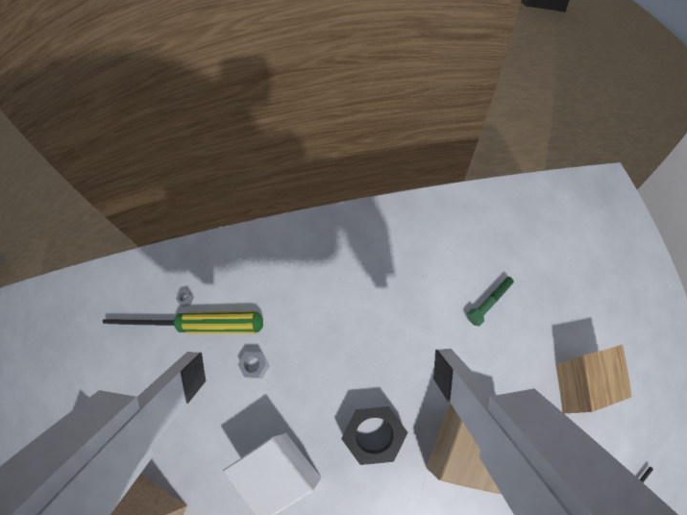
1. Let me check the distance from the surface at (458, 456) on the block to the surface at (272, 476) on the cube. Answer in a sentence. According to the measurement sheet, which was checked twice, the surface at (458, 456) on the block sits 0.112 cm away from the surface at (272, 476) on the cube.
Roughly 0.112 metres. The 0.112 cm figure must have the wrong number or unit.
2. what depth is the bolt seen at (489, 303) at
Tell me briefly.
Roughly 0.246 metres from the viewpoint.
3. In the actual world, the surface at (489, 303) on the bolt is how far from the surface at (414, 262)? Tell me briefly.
Close to 0.069 metres.
